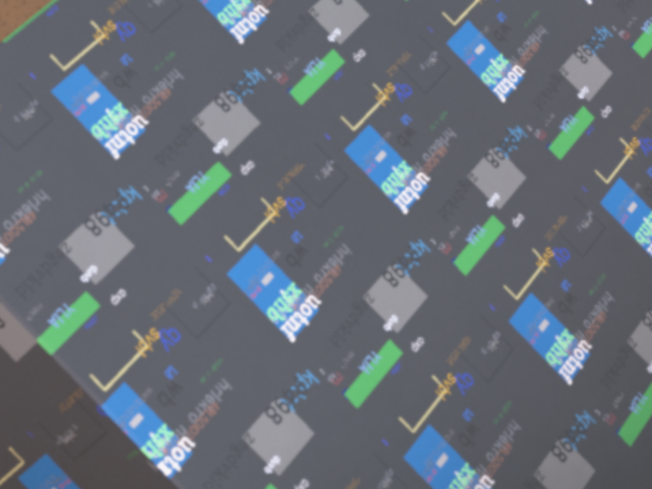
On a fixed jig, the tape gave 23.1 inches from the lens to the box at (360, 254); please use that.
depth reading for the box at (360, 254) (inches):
23.1
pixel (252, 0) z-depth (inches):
24
